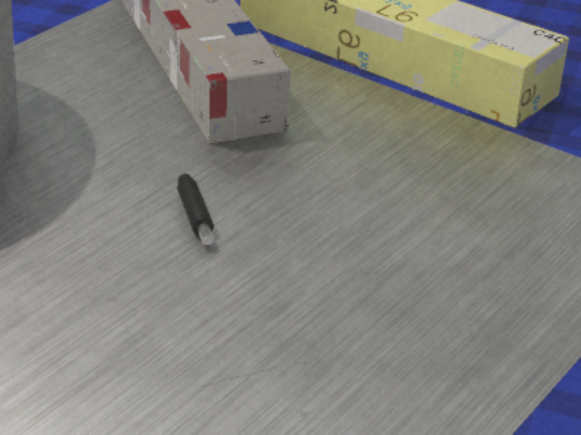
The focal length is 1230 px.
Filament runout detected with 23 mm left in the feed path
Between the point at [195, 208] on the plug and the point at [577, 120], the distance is 225 mm.
